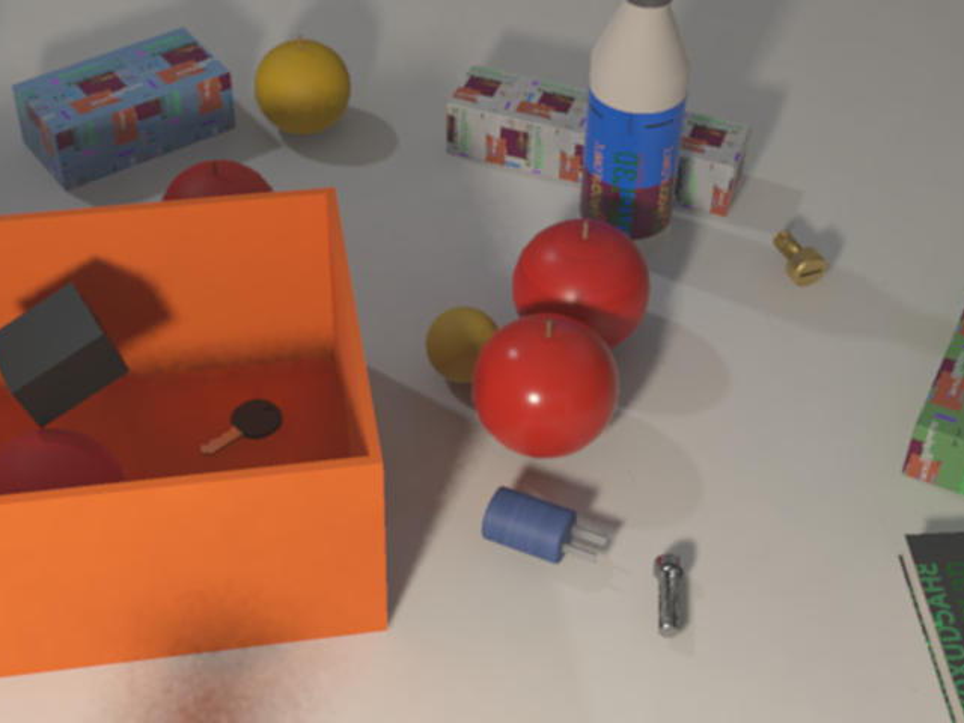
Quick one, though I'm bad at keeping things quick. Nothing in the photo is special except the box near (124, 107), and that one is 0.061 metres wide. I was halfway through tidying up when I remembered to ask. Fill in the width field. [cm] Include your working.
Real span = 6.1 cm (from the question)
Answer: 6.1 cm
